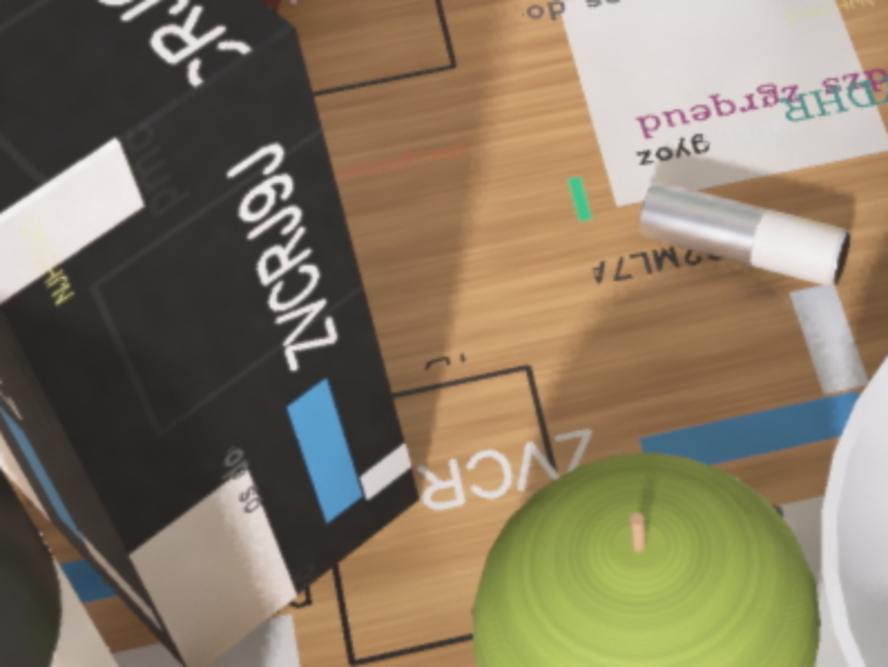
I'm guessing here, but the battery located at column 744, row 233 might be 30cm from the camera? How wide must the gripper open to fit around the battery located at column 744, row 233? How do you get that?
Distance from the camera ≈ 49.3 cm
Edge pixels: (736, 259), (751, 205)
Apparent size = sqrt((751 - 736)^2 + (259 - 205)^2) = 56 px
Focal length ≈ 2050 px
Real size = distance from the camera * apparent size / focal length = 49.3 * 56 / 2050 = 1.3 cm
